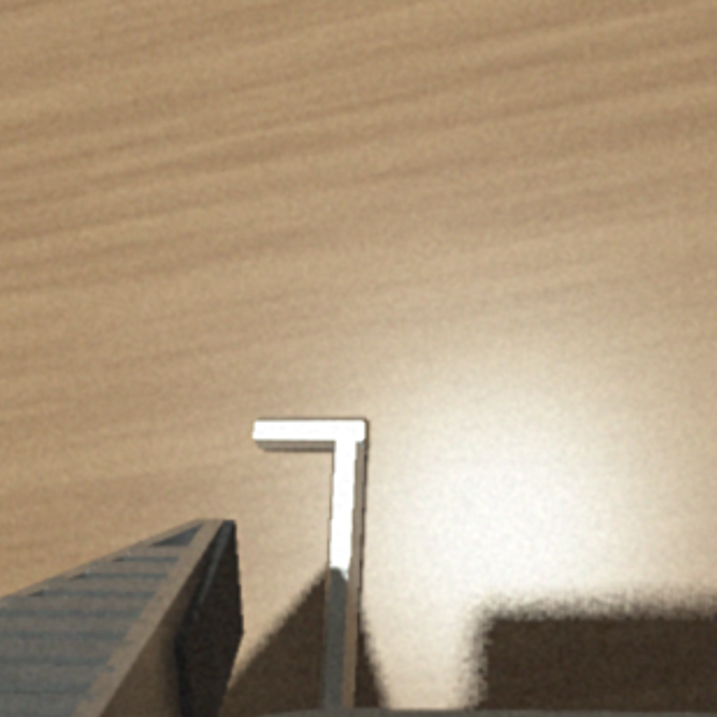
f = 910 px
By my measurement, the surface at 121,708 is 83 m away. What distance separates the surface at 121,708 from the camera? I think there's been a mix-up: it looks like 83 mm, not 83 m.
